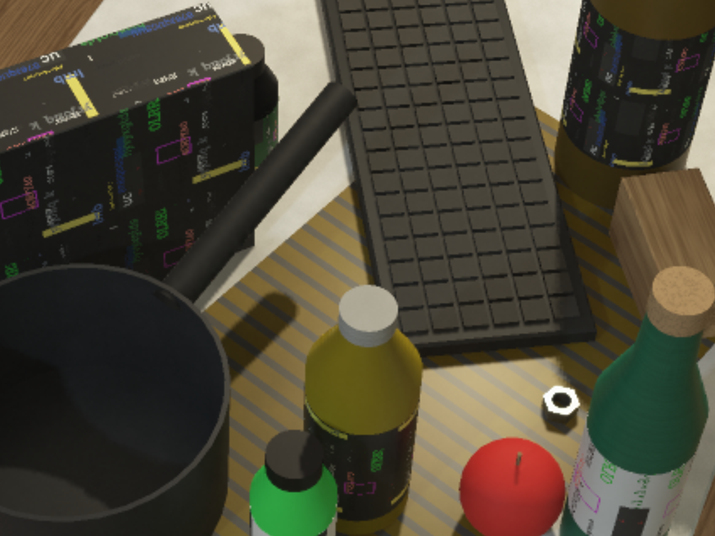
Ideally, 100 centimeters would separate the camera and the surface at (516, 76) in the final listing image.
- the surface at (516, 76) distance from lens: 125.3 centimeters
